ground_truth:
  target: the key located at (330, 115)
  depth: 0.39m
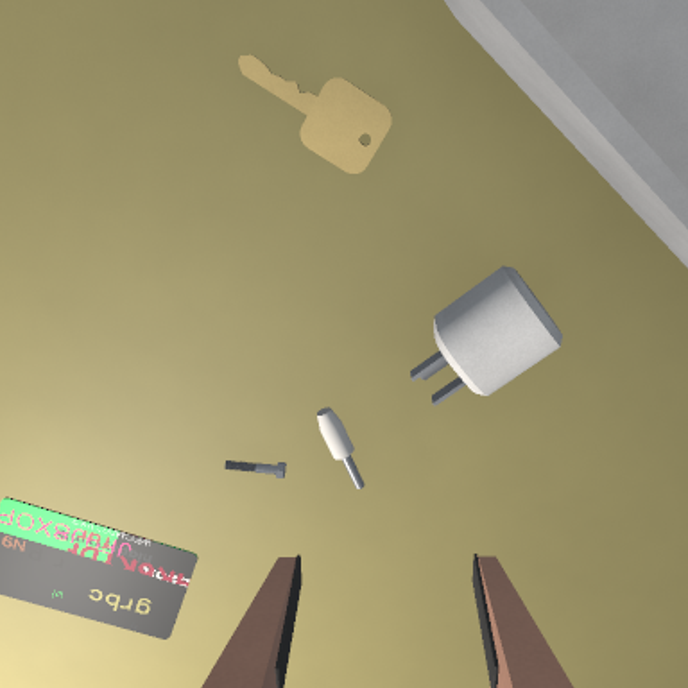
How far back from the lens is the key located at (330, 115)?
0.39m
